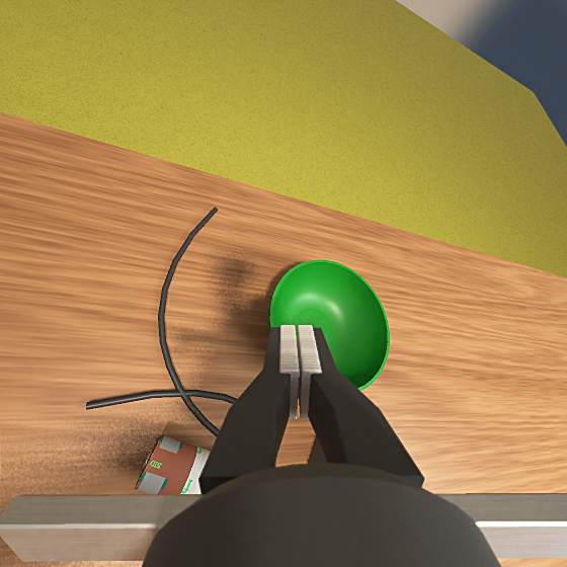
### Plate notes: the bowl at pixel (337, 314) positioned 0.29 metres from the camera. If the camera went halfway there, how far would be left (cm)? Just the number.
14.5

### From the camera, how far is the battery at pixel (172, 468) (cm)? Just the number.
16.6

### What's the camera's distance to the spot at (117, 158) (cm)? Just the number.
26.9

